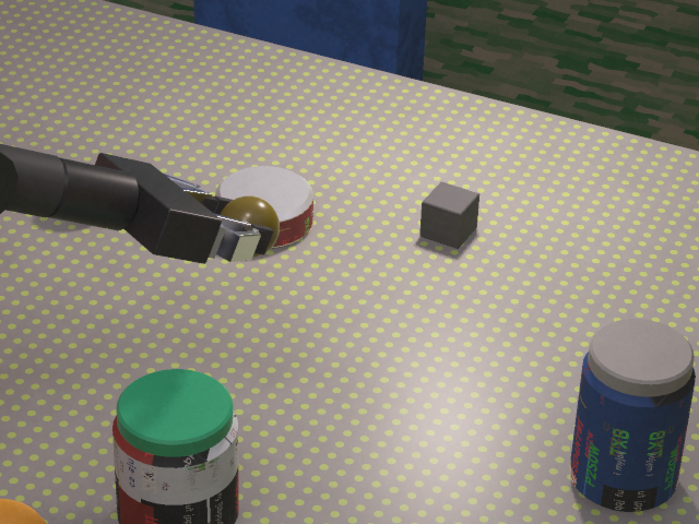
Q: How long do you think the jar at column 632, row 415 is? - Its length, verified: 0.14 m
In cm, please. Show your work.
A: Real size = 14.0 cm (from the question)
So the length is 14.0 cm.
